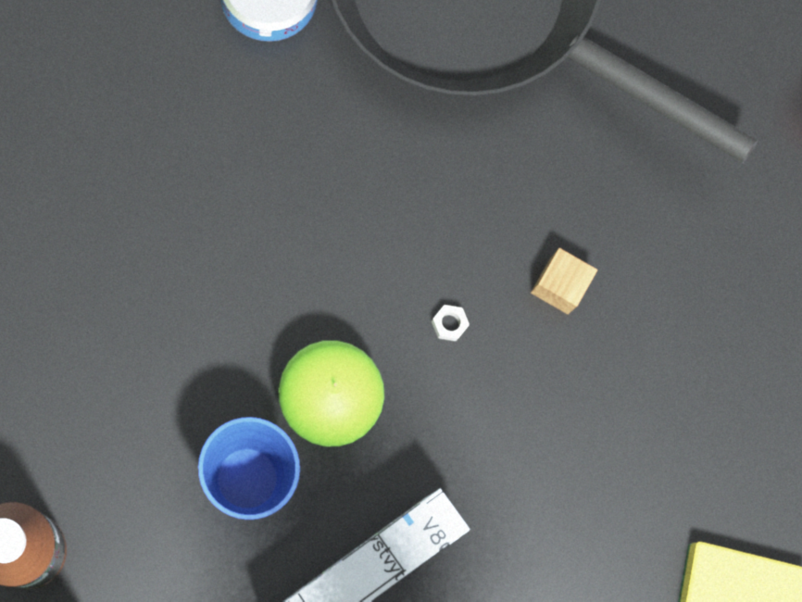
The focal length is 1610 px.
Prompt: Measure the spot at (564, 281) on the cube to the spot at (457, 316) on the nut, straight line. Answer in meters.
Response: 0.09 m

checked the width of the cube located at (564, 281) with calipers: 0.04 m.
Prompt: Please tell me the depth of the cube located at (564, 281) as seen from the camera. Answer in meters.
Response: 1.41 m

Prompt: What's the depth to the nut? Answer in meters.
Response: 1.43 m

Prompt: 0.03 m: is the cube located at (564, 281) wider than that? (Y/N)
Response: Y

